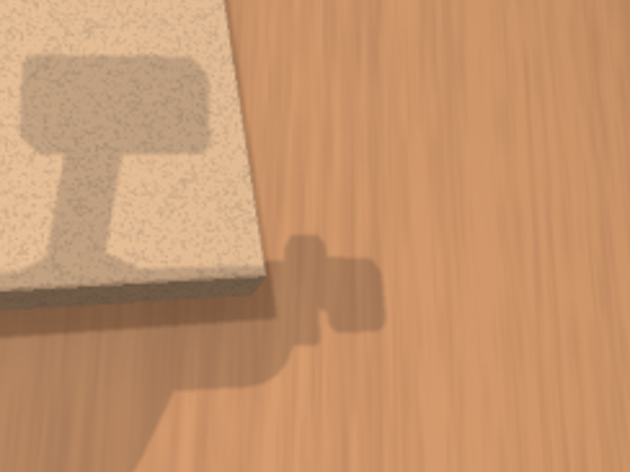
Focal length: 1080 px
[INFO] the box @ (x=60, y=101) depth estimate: 34.1 cm
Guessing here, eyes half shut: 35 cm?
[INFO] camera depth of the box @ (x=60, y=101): 34.1 cm
